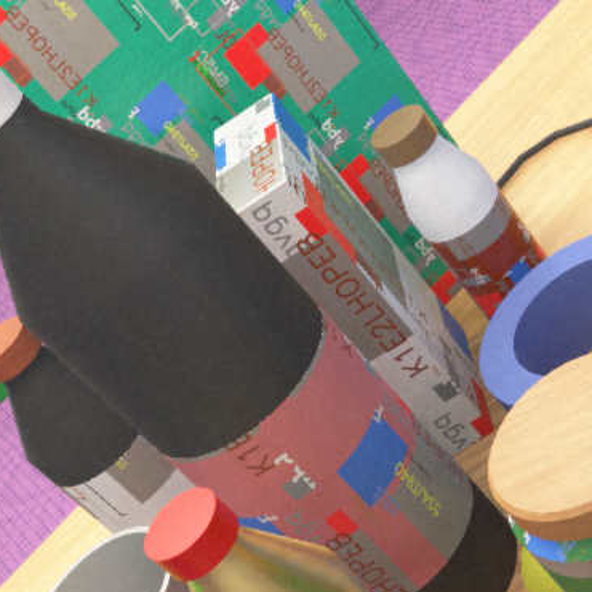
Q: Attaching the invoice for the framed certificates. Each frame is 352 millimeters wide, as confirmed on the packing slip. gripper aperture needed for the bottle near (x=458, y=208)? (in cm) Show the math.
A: Depth ≈ 70.6 cm
Edges: (421, 231), (491, 177)
Size in pixels = √((491 − 421)² + (231 − 177)²) = 88 px
Focal length ≈ 1440 px
Actual size = depth × size in pixels ÷ focal length = 70.6 × 88 ÷ 1440 = 4.3 cm
